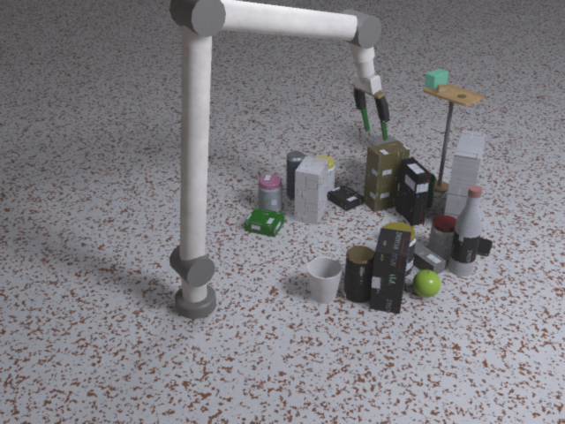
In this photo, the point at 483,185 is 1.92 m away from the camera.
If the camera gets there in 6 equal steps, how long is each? 0.32 m
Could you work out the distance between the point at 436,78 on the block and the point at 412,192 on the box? 0.33 m
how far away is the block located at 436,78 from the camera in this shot 1.75 m
